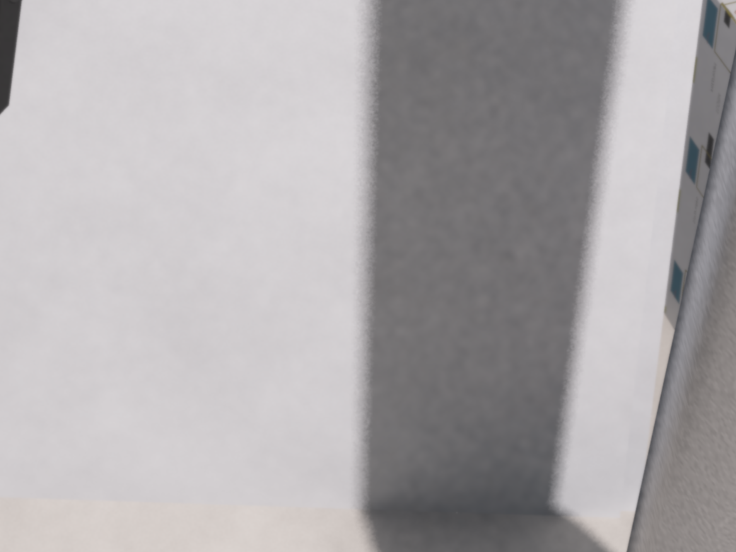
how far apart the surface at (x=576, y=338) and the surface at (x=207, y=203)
143 millimeters
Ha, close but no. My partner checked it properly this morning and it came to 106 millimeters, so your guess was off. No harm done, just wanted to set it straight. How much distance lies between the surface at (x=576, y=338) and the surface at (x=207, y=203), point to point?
106 millimeters
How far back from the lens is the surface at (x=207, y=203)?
483 millimeters
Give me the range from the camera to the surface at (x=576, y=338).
511 millimeters
